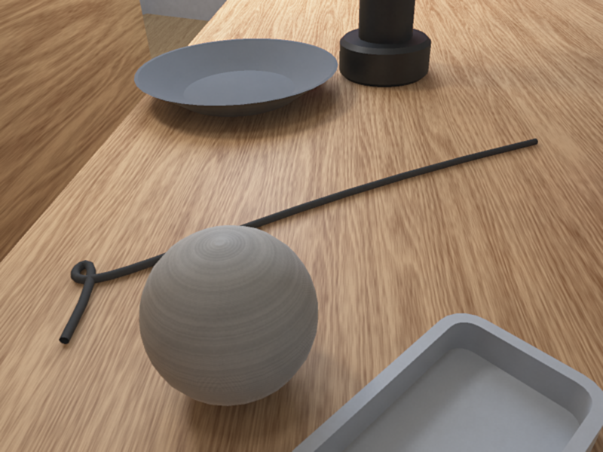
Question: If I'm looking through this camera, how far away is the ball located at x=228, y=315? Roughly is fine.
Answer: Around 0.17 m

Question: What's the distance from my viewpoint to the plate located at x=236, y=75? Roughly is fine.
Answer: Around 0.51 m

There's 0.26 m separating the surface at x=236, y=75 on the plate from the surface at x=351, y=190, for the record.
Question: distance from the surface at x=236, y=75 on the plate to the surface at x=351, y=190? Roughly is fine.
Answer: 0.26 m

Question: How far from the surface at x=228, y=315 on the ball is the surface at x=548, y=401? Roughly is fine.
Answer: Around 0.14 m

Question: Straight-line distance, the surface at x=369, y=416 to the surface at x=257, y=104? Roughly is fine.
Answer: Around 0.3 m

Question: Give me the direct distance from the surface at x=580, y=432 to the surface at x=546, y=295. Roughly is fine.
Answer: Around 0.1 m

